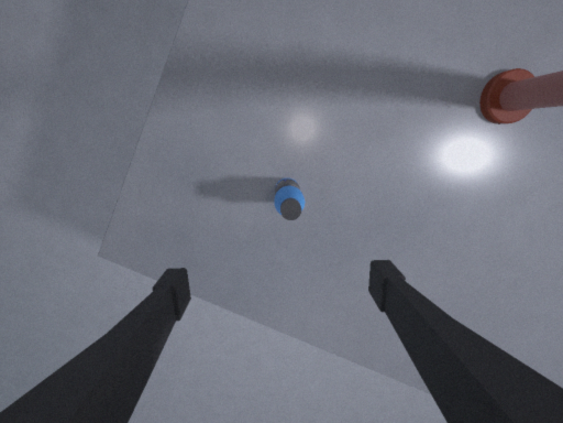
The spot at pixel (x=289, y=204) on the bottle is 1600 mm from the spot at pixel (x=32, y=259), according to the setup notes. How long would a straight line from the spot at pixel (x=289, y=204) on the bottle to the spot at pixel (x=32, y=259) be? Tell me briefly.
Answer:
That's given as 1600 mm.
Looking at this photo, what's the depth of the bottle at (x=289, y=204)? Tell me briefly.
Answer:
It's 384 mm away.
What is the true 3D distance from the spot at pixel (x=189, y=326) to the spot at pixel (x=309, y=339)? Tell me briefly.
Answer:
I get 1052 mm.
